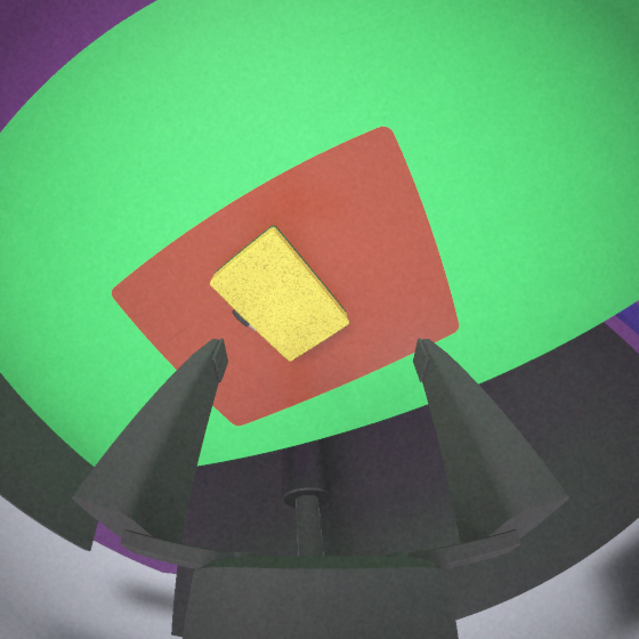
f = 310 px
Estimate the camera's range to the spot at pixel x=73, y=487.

38cm.

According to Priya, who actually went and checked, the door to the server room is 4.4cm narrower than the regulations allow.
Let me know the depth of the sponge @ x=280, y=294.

26.9cm.

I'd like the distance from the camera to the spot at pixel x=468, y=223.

27.1cm.

